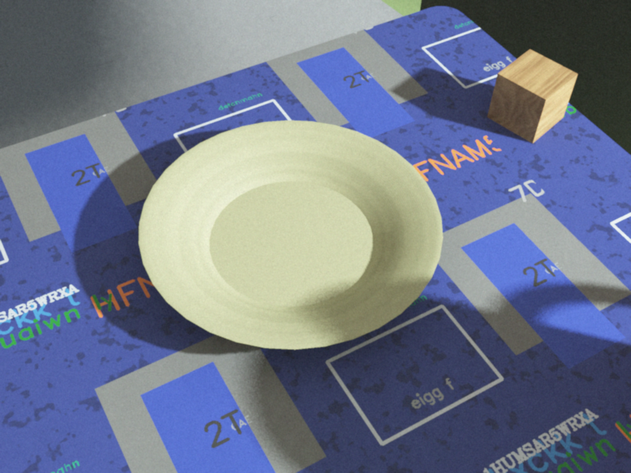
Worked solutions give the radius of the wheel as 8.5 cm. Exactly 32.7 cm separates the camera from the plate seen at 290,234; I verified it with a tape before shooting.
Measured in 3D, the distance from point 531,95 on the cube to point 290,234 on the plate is 12.8 cm.
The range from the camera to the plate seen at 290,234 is 32.7 cm.
